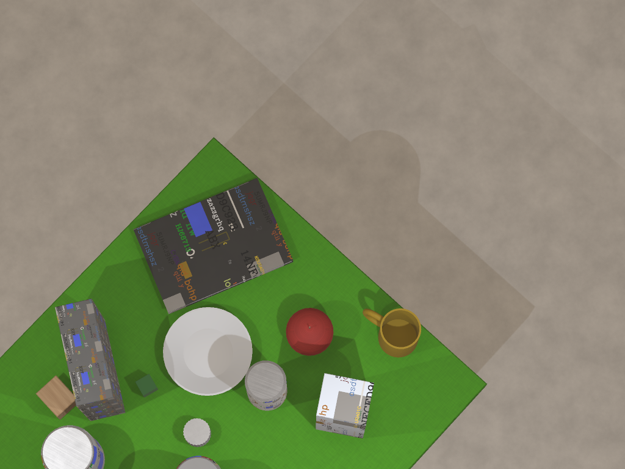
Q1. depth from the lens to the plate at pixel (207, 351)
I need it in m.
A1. around 3.1 m

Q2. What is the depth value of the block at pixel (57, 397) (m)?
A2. around 3.1 m

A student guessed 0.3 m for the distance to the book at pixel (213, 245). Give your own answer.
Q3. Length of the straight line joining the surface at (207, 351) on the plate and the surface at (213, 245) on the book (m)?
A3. around 0.2 m

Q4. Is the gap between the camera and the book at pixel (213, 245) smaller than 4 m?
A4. yes

